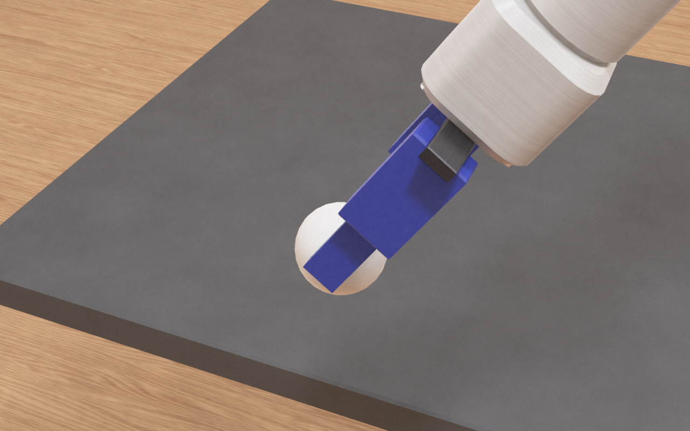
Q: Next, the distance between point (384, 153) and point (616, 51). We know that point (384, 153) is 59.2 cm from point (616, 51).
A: 59.2 cm
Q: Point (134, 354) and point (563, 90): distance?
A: 147.8 cm
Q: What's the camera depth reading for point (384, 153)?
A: 99.5 cm
